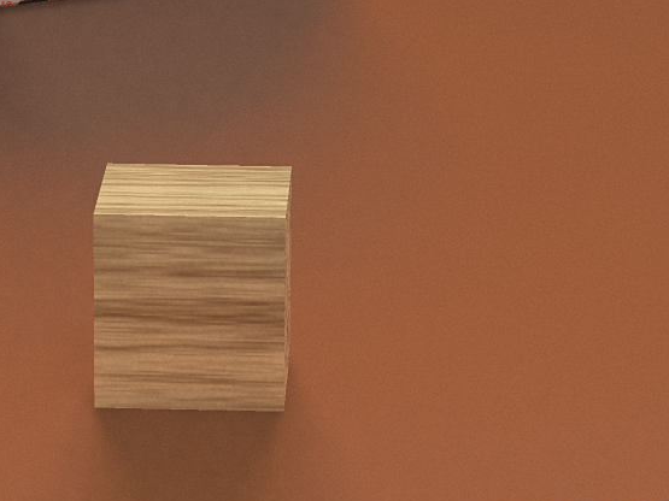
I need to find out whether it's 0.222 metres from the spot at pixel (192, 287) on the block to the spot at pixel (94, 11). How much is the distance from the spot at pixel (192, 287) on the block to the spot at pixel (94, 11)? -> 0.264 metres
